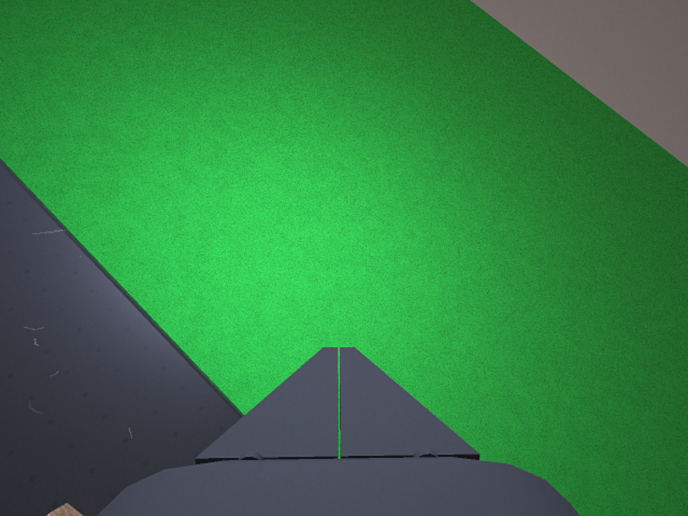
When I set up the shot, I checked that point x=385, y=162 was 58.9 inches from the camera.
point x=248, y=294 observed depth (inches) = 39.6
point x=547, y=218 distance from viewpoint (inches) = 66.5
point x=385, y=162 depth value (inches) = 58.9
